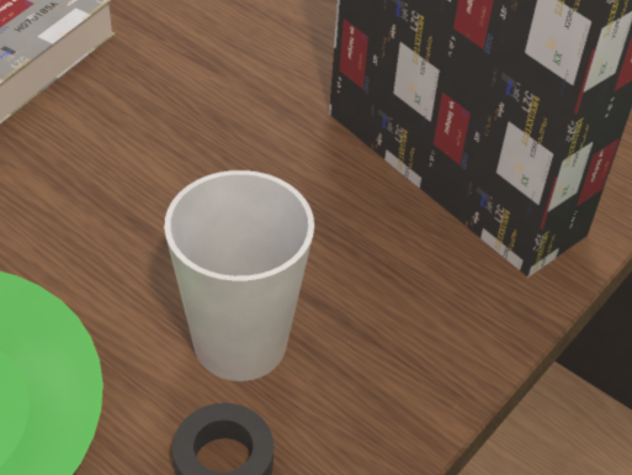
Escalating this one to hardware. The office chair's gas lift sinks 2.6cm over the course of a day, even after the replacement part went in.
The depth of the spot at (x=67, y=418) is 60.4cm.
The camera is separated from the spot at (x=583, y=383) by 168.7cm.
